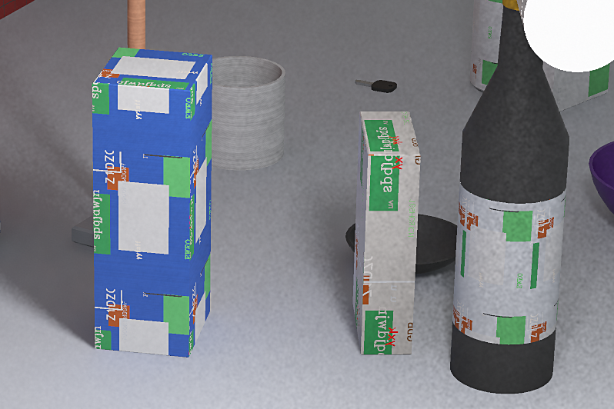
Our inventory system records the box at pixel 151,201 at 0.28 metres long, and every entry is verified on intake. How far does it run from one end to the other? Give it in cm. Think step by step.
Real span ~ 28.0 cm, as given
So the length is 28.0 cm.
